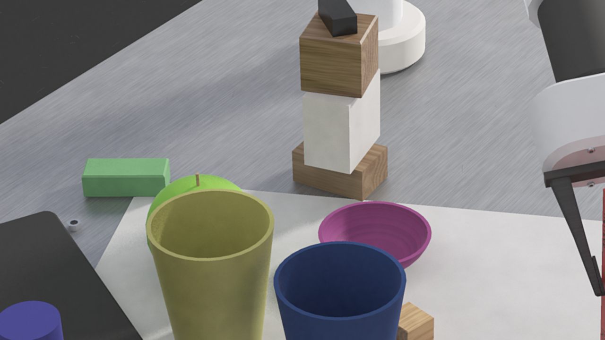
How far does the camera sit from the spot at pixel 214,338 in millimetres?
Around 1011 millimeters.
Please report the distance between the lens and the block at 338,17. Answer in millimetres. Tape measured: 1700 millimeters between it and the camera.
1700 millimeters.
